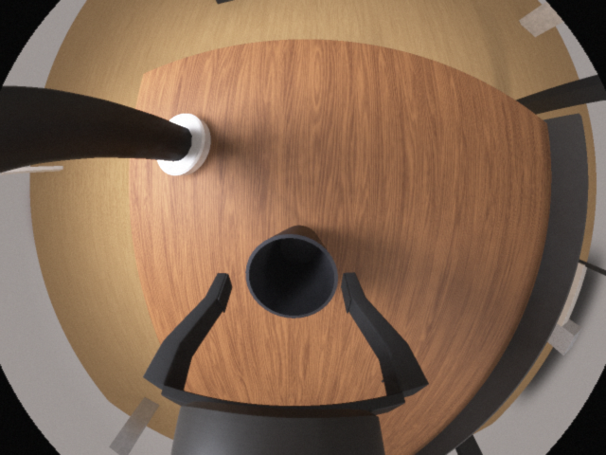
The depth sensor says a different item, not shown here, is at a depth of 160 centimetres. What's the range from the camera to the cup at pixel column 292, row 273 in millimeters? It's 246mm away.
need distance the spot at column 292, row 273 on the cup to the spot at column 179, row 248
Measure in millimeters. Estimated: 185mm.
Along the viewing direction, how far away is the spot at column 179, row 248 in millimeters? Roughly 282mm.
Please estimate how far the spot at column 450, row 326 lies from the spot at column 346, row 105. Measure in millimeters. The distance is about 412mm.
